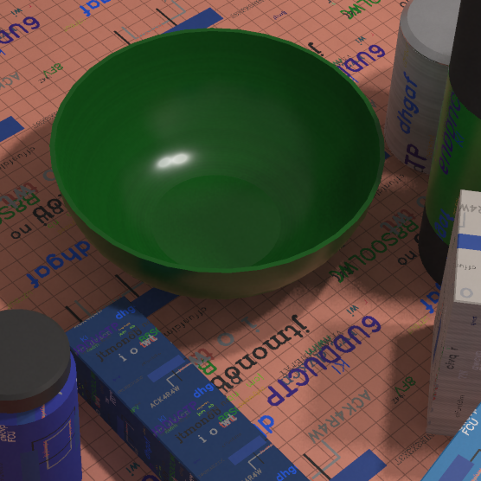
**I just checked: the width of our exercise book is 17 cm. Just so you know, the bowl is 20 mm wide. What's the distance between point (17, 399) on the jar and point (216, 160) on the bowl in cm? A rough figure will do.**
30 cm

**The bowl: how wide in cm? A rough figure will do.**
I think there's been a mix-up: it looks like 20 cm, not 20 mm.

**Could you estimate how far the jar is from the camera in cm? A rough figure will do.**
82 cm

